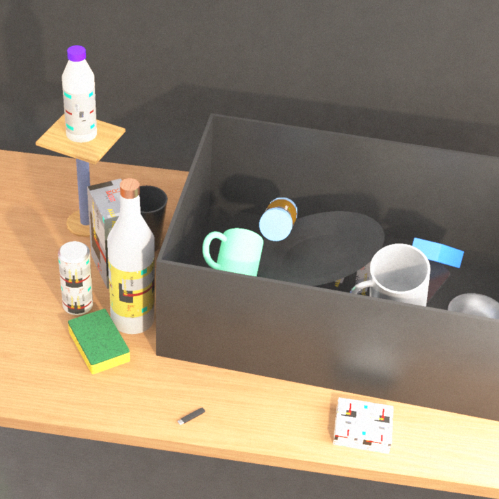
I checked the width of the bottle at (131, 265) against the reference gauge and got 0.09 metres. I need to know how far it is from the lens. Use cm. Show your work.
Physical size = 9.0 cm, as given
Edge pixels: (108, 255), (154, 255)
Size in the image = 154 − 108 = 46 px
Focal length ≈ 1000 px
Depth = focal length × physical size ÷ size in the image = 1000 × 9.0 ÷ 46 = 195.7 cm
